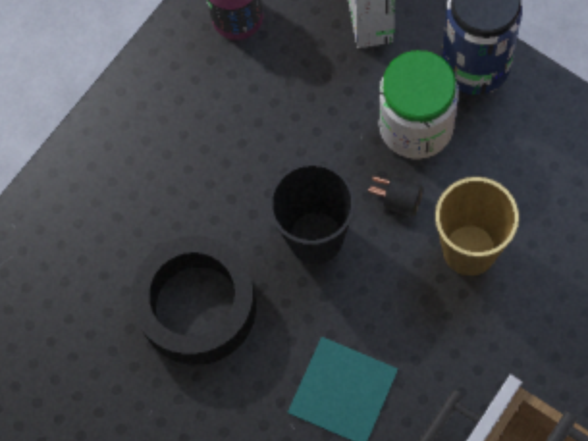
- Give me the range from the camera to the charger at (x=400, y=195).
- 1.39 meters.
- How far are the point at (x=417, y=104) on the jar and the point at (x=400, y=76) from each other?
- 0.03 meters.
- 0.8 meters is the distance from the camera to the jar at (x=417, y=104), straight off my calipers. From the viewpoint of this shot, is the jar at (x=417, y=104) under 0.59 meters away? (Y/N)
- N.
